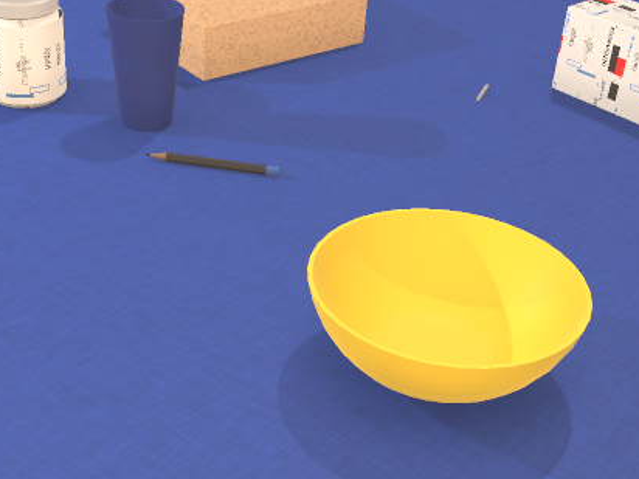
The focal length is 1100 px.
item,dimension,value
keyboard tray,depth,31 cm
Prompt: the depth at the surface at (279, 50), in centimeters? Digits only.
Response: 109.7

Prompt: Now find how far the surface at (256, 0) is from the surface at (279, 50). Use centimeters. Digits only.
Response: 5.4

